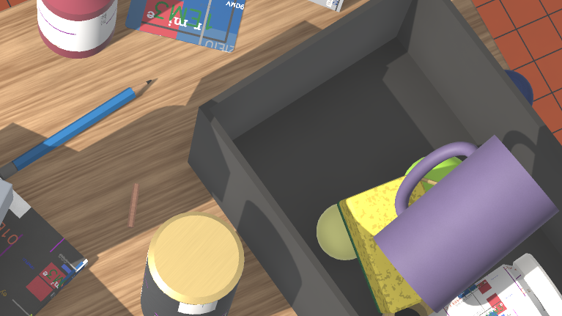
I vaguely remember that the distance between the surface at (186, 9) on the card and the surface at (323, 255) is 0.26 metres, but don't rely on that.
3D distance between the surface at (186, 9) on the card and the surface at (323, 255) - 0.22 metres
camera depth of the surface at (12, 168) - 1.45 metres
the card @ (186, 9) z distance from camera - 1.51 metres
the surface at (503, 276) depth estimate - 1.38 metres
